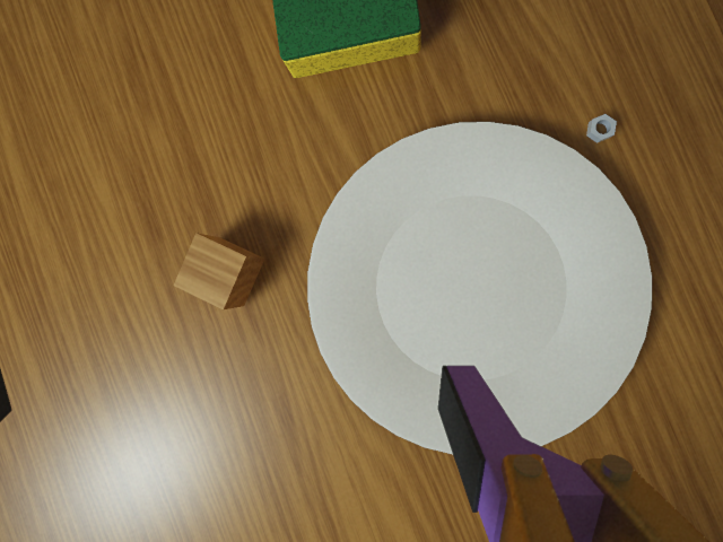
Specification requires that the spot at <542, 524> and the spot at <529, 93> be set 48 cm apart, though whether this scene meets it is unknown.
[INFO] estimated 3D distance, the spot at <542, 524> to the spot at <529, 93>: 35 cm
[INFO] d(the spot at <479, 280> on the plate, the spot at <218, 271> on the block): 19 cm
